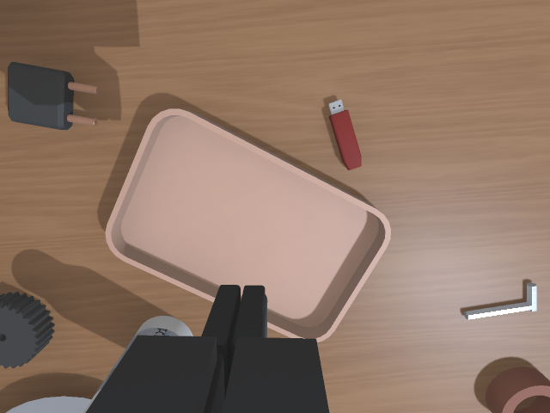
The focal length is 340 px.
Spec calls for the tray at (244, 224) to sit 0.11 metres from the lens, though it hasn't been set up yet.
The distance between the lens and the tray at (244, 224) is 0.23 metres.
